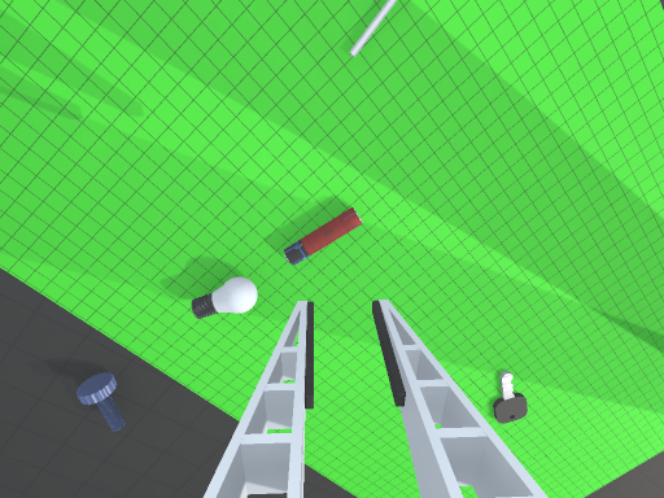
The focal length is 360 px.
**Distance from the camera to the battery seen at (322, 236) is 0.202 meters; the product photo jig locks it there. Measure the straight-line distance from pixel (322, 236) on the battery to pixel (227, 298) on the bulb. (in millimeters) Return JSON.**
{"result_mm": 64}

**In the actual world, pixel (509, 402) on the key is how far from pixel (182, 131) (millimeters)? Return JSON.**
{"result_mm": 298}

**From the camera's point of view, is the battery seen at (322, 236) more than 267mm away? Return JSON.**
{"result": false}

